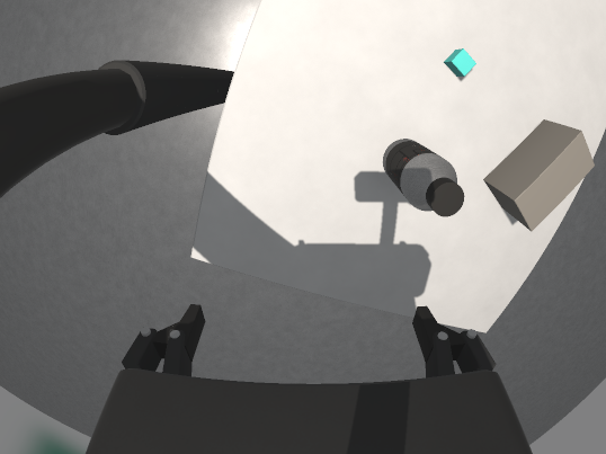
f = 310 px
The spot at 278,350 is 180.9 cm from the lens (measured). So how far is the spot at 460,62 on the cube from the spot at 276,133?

21.7 cm

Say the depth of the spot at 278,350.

180.9 cm

